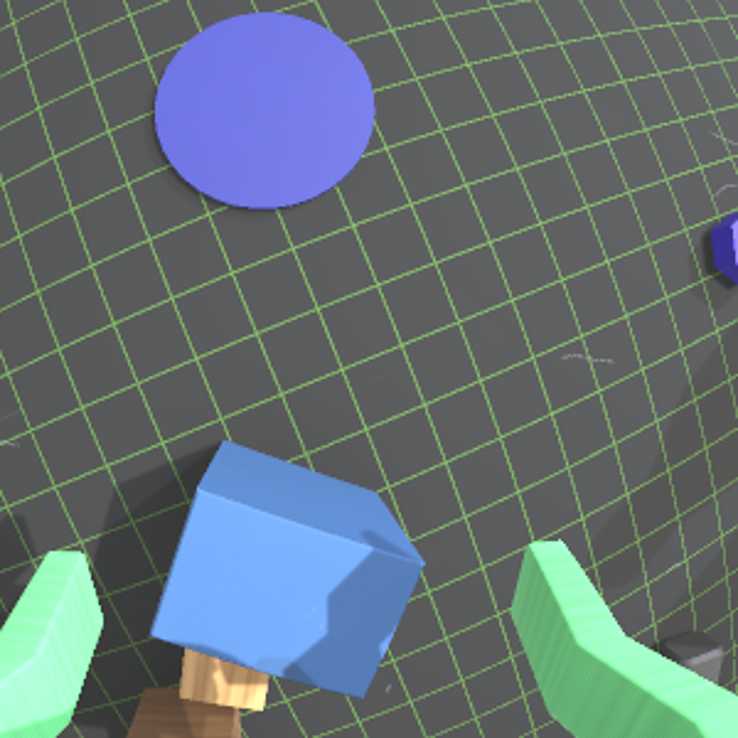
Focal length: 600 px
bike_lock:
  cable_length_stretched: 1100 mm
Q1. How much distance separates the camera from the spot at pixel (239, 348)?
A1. Approximately 232 mm

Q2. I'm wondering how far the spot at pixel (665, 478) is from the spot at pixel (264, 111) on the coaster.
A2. Approximately 247 mm

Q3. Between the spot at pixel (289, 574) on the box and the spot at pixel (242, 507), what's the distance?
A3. Approximately 23 mm

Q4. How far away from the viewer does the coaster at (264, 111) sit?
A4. Approximately 226 mm

